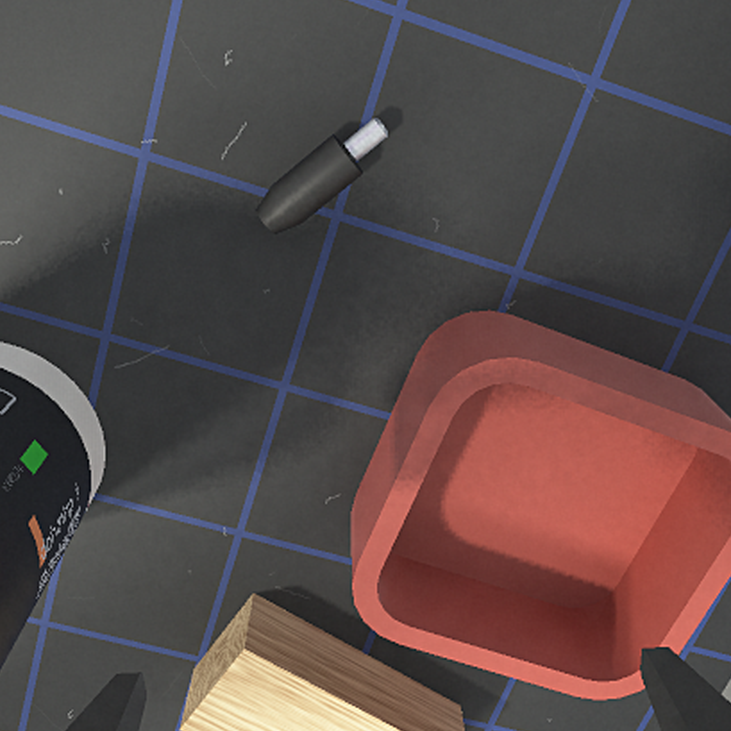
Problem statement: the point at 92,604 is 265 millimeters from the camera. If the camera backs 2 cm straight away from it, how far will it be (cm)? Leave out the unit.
28.5
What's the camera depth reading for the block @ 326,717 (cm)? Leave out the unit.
25
